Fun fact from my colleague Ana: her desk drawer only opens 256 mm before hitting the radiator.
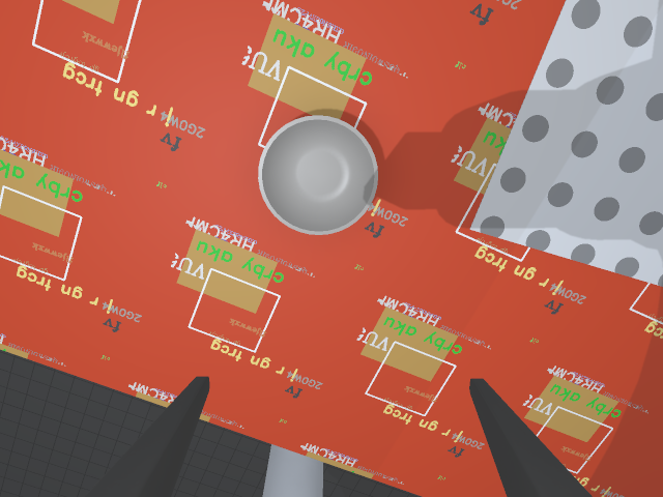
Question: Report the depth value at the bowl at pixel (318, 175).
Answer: approximately 364 mm

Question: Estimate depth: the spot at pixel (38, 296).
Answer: approximately 403 mm

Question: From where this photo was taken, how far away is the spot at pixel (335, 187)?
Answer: approximately 367 mm

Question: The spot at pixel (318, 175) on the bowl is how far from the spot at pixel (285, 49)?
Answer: approximately 98 mm

